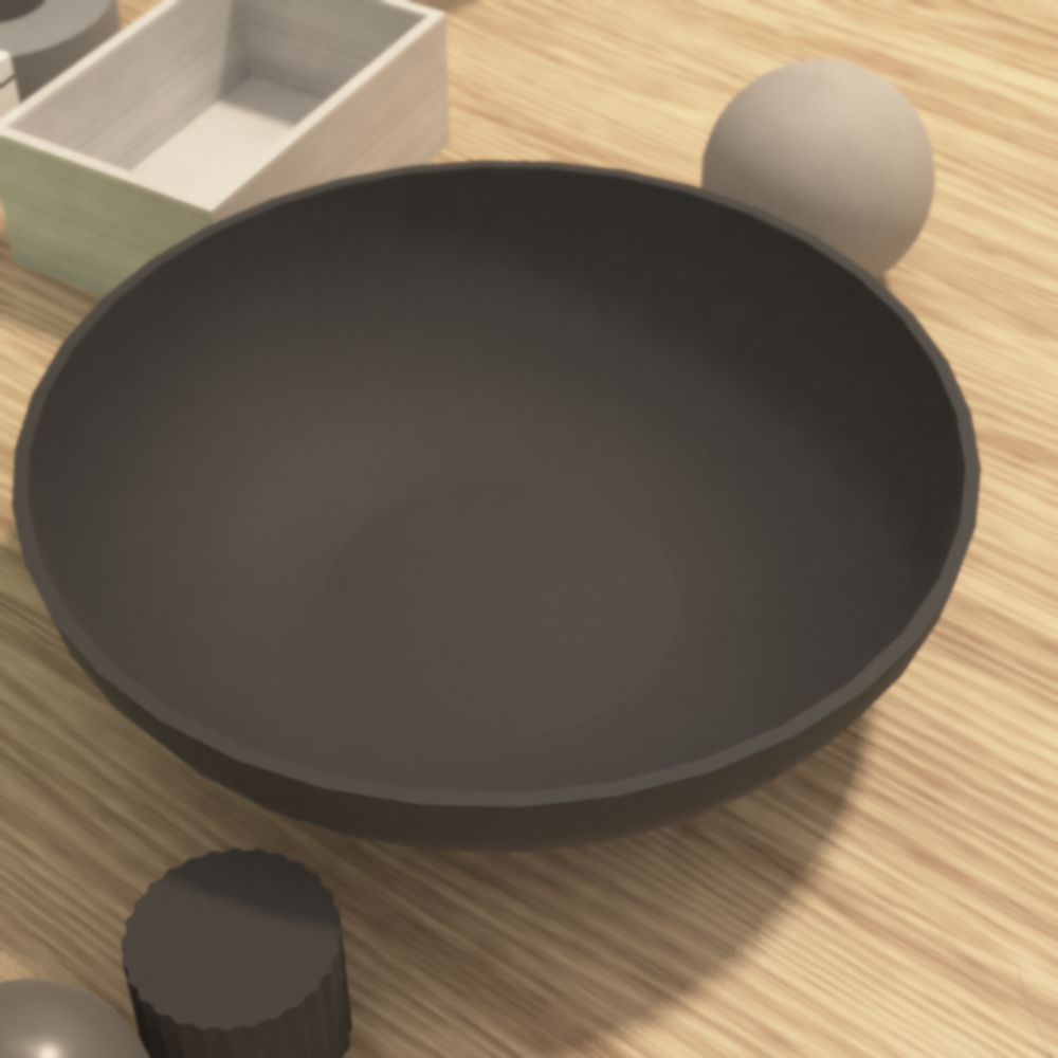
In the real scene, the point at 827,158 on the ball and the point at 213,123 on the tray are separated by 7.2 inches, point to point.
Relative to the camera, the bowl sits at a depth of 18.6 inches.
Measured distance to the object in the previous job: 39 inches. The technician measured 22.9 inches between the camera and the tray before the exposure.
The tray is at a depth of 22.9 inches.
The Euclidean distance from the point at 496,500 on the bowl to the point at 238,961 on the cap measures 5.8 inches.
